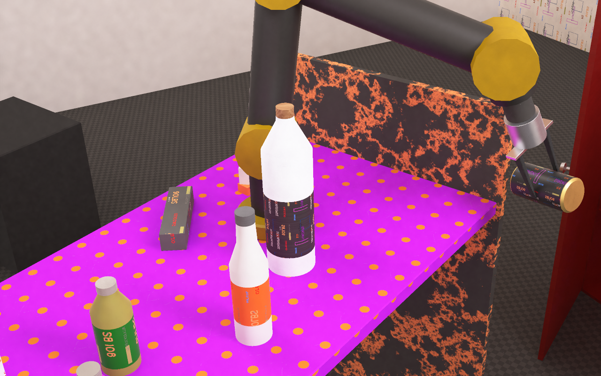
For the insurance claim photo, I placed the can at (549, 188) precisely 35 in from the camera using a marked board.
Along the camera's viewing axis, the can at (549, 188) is 35 in out.
